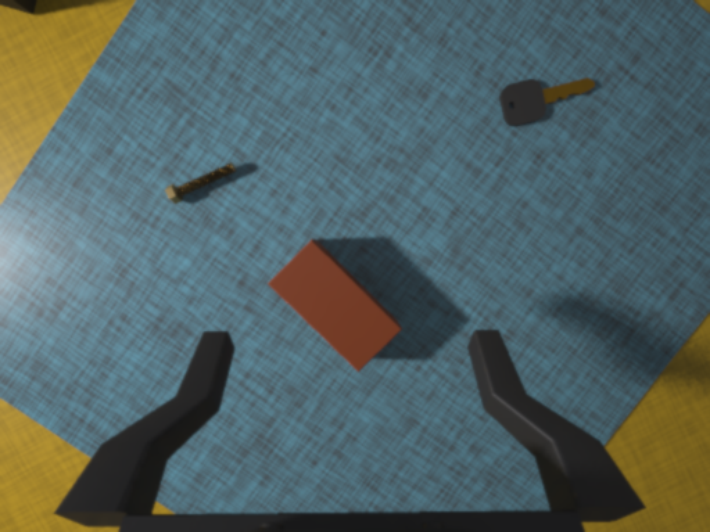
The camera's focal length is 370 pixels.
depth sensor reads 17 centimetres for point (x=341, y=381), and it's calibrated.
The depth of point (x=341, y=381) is 17 centimetres.
